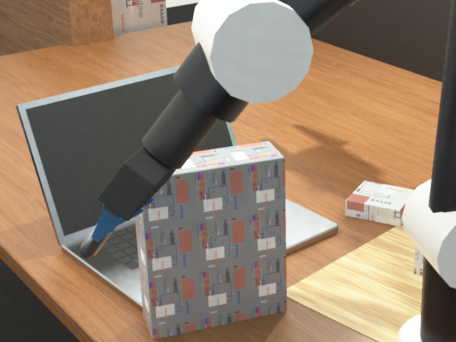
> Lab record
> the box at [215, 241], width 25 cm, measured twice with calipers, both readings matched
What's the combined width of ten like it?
250 cm.
